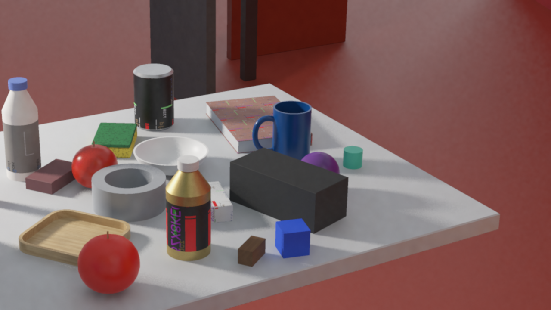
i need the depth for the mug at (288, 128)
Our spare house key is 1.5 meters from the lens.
1.81 meters
